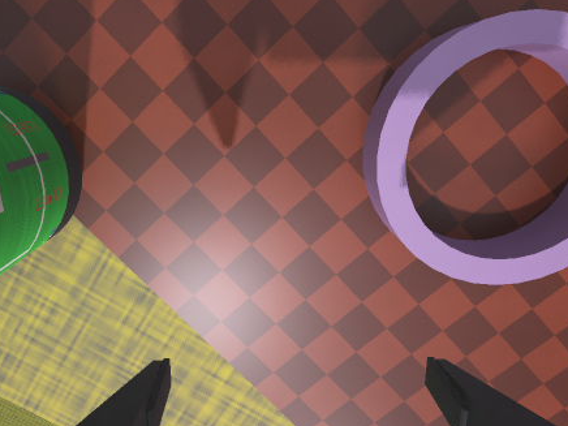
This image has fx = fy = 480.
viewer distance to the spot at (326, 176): 20.1 cm
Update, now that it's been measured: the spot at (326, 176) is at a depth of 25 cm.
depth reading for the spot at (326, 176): 25 cm
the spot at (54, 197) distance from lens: 20.8 cm
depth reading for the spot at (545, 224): 25.3 cm
